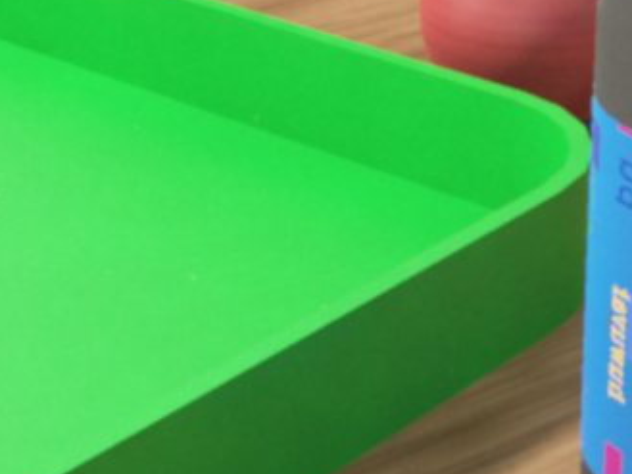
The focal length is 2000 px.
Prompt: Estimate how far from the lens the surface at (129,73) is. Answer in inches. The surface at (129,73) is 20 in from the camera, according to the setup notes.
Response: 20 in

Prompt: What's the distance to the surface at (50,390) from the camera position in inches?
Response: ~15 in

